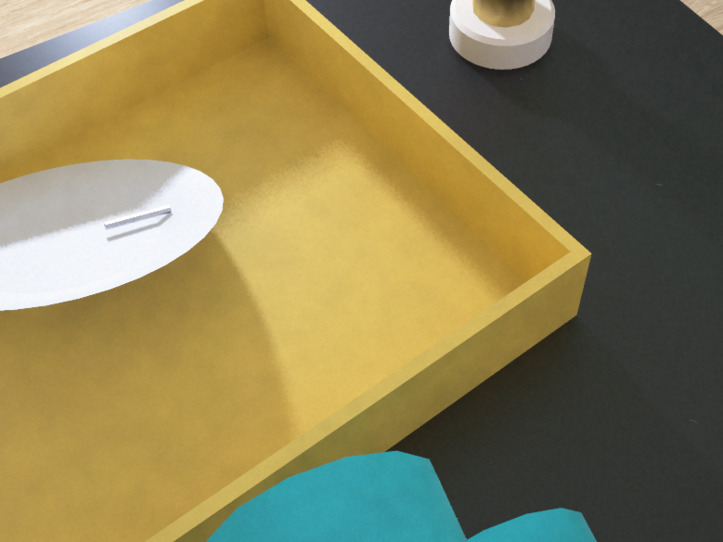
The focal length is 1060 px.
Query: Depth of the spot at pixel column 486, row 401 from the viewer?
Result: 73.6 centimeters
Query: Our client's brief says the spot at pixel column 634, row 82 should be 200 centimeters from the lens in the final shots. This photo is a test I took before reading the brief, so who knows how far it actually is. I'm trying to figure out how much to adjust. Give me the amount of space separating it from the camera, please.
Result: 91.7 centimeters
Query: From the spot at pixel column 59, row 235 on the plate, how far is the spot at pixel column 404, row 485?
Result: 49.1 centimeters
